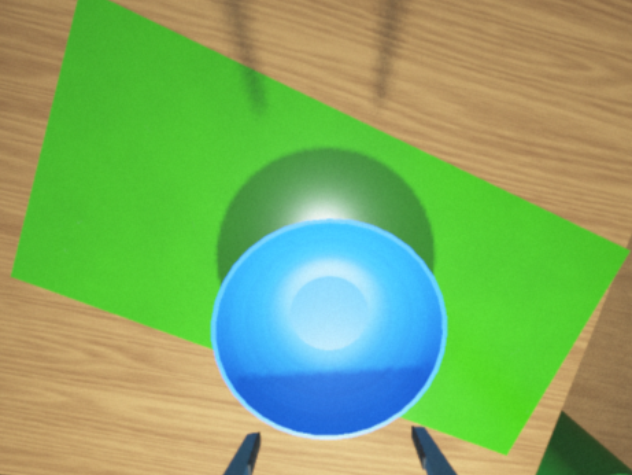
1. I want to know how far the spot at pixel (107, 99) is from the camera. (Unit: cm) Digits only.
28.2
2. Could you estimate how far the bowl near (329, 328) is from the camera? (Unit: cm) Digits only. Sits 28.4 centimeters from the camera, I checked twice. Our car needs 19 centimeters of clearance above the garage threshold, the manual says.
28.4
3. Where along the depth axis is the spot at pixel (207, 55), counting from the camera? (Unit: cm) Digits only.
27.1
